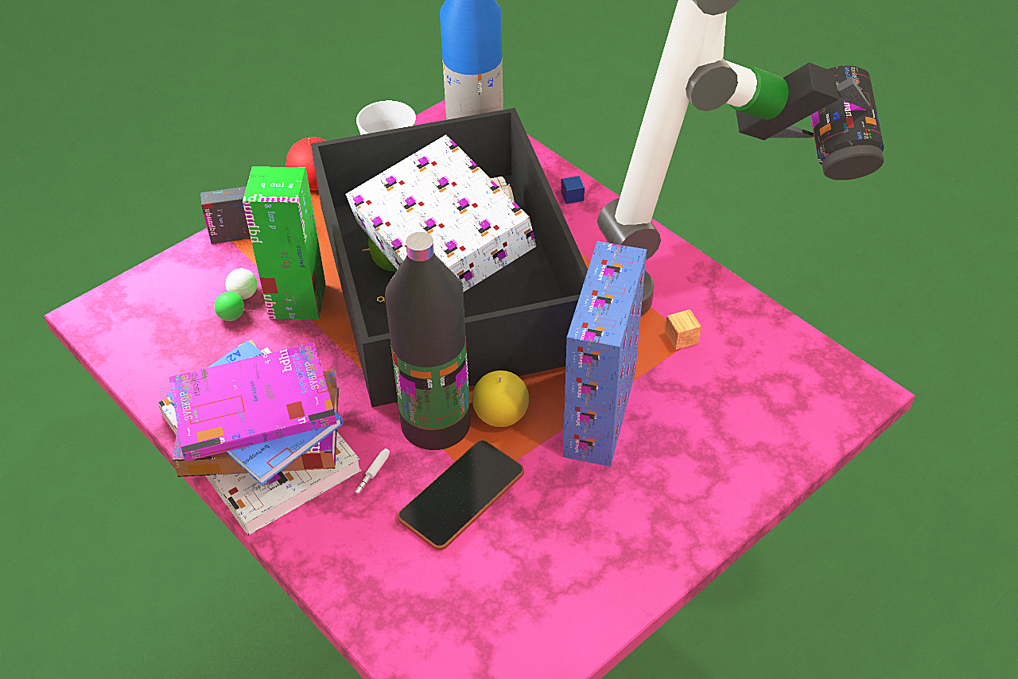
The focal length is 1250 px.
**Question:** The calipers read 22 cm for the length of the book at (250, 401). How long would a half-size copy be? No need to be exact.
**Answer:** 11 cm

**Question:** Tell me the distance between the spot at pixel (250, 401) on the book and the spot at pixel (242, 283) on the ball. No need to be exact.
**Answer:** 33 cm

